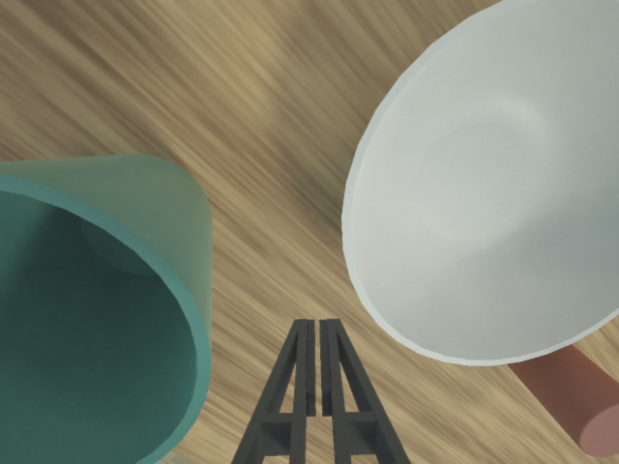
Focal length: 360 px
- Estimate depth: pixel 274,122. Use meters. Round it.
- approx. 0.15 m
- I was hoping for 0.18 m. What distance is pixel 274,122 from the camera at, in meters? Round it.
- approx. 0.15 m
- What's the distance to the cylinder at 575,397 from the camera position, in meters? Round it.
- approx. 0.15 m
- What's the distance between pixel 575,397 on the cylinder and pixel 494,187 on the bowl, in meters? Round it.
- approx. 0.09 m
